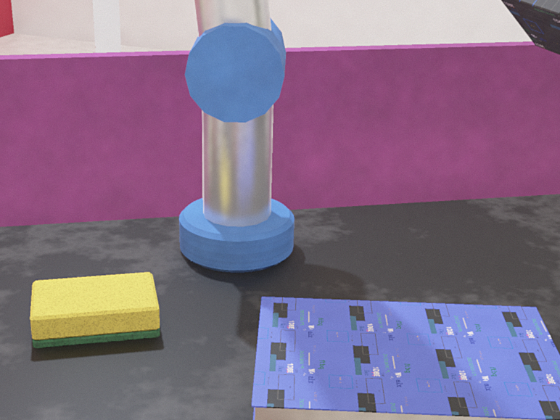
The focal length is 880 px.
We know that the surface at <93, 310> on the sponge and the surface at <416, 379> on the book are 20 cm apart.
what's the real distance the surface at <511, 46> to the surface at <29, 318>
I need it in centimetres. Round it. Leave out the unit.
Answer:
56
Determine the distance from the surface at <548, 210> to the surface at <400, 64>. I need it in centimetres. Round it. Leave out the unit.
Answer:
22
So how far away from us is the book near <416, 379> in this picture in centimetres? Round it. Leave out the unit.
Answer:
47
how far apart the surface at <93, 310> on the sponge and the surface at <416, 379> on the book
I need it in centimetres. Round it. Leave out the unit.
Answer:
20
